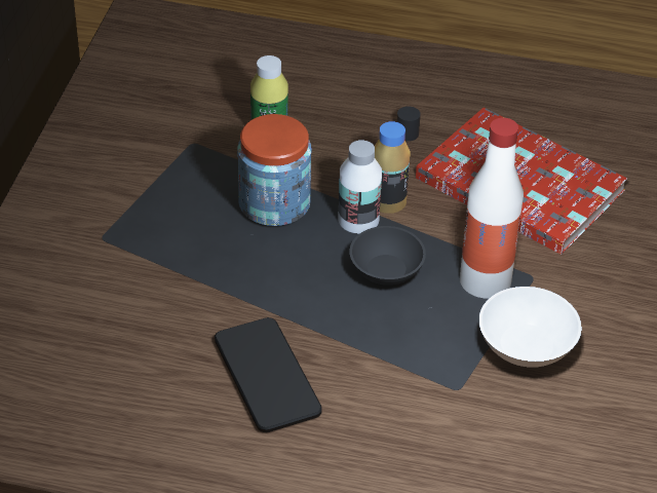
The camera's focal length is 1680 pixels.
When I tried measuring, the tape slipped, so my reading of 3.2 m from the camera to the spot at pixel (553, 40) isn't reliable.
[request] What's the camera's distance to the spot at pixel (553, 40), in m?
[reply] It's roughly 3.31 m from the lens.
